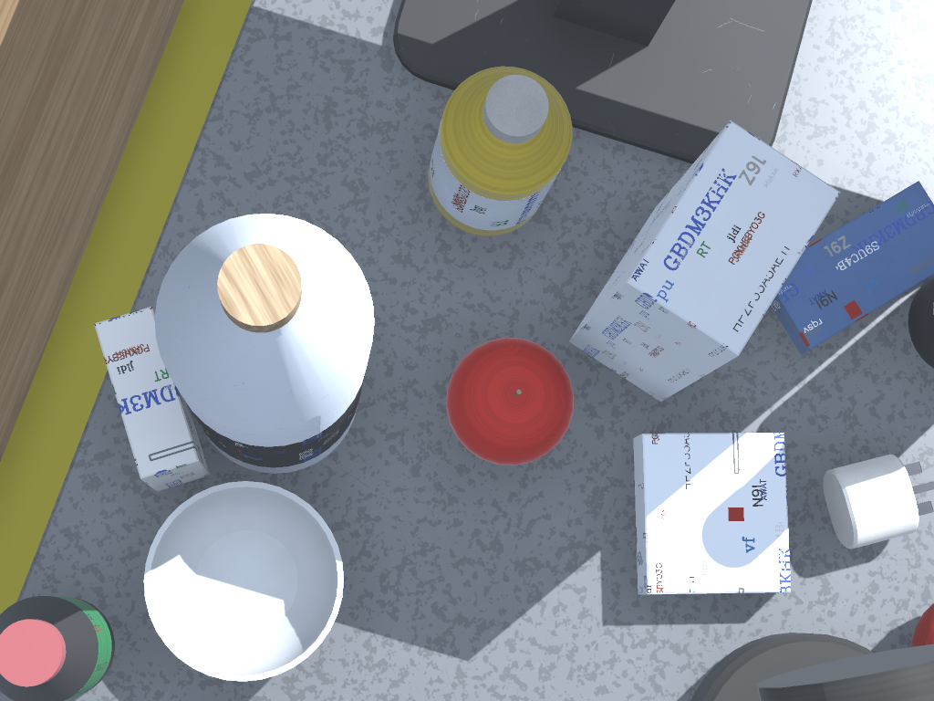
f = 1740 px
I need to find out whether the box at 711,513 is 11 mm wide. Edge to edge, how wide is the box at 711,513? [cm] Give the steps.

Depth ~ 91.7 cm
Edge pixels: (636, 515), (786, 510)
Span in pixels = sqrt((786 - 636)**2 + (515 - 510)**2) = 150 px
Physical span = depth * span in pixels / focal length = 91.7 * 150 / 1740 = 7.9 cm
